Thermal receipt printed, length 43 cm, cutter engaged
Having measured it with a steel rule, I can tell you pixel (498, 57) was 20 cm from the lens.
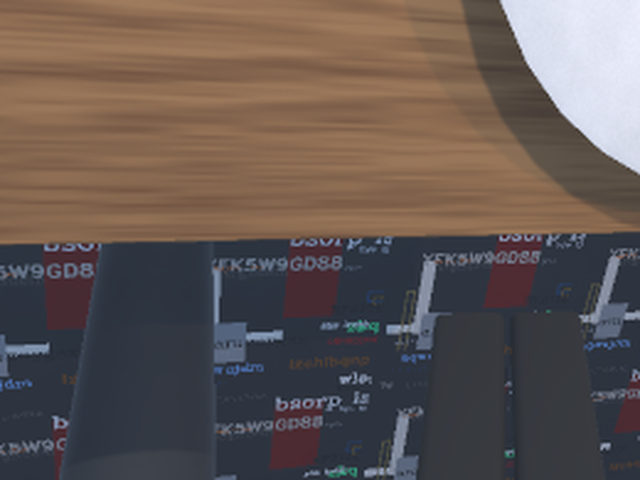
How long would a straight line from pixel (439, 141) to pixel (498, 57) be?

2.6 cm

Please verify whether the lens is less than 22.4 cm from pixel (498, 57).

yes

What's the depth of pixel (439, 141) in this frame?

21.2 cm

